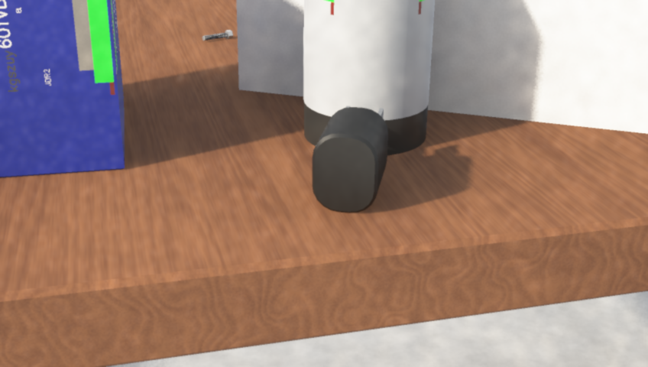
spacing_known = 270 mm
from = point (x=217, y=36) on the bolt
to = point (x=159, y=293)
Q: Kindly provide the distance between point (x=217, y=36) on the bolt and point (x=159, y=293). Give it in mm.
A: I get 270 mm.
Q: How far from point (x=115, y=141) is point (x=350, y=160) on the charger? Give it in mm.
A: 92 mm
